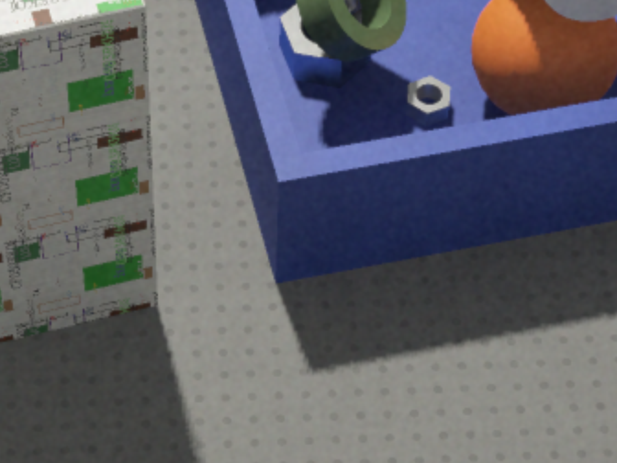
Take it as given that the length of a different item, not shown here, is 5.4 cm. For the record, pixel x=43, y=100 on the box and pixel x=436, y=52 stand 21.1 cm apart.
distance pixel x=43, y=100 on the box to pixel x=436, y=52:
21.1 cm
